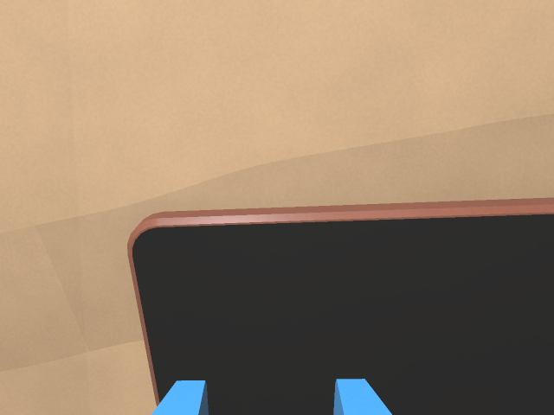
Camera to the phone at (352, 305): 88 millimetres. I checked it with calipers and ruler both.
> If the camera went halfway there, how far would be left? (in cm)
4.4
